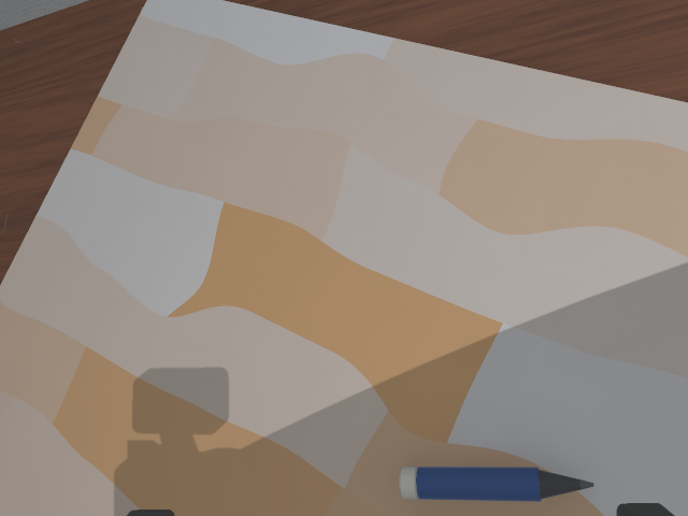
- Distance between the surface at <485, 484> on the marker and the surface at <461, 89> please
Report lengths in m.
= 0.217
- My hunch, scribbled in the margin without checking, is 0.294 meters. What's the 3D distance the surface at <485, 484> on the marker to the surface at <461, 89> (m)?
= 0.217
